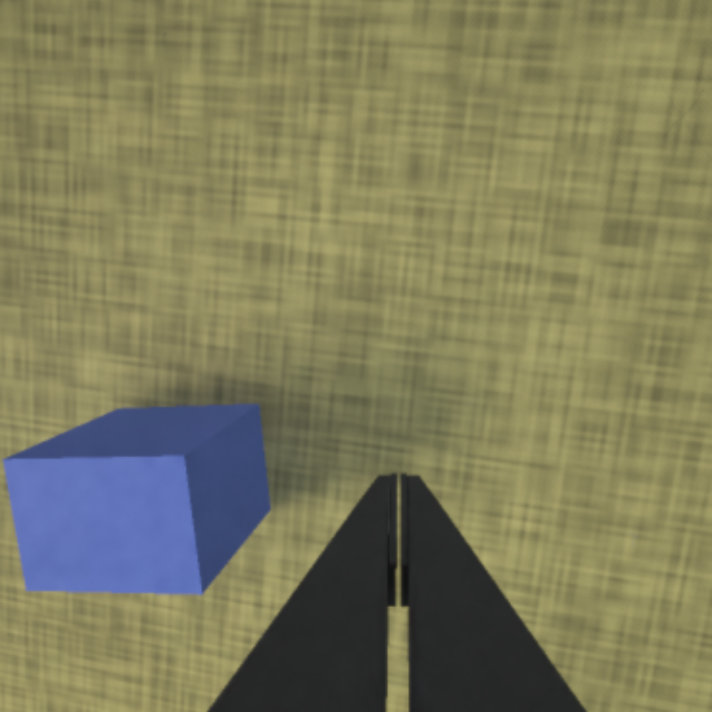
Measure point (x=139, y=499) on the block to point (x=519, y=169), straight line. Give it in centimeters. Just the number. 16.3
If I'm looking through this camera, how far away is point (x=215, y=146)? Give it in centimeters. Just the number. 22.1
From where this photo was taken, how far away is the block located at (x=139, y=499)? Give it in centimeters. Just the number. 18.4
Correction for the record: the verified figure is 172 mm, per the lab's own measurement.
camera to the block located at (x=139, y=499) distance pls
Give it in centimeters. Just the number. 17.2
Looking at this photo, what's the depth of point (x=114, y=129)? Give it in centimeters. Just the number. 21.3
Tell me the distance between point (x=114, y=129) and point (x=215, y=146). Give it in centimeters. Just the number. 3.8
